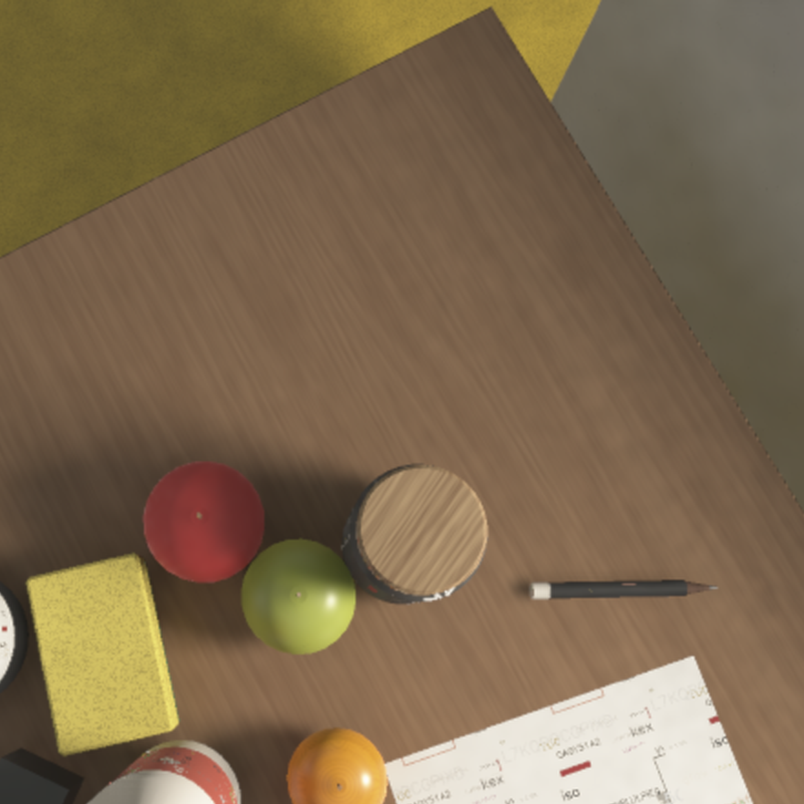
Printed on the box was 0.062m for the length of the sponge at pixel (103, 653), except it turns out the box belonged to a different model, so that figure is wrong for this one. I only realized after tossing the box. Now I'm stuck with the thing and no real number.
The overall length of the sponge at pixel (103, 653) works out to 0.109m.
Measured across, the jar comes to 0.079m.
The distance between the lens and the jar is 0.614m.
